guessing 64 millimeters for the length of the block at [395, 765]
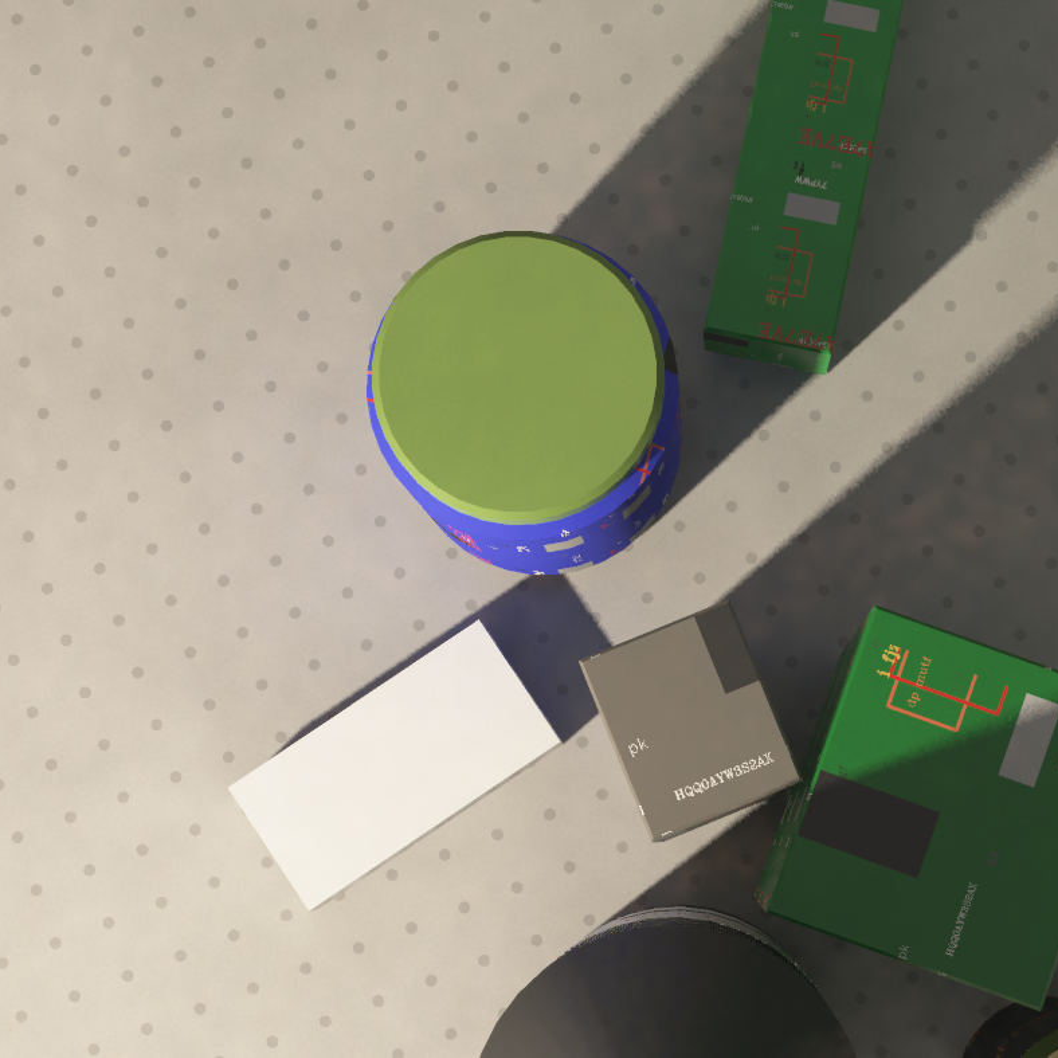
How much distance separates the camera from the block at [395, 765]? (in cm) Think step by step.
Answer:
Actual span ≈ 8.6 cm
Edges: (270, 850), (521, 682)
Span in the image = √((521 − 270)² + (850 − 682)²) = 302 px
Focal length ≈ 3230 px
Distance from the camera = focal length × actual span / span in the image = 3230 × 8.6 / 302 = 92.0 cm
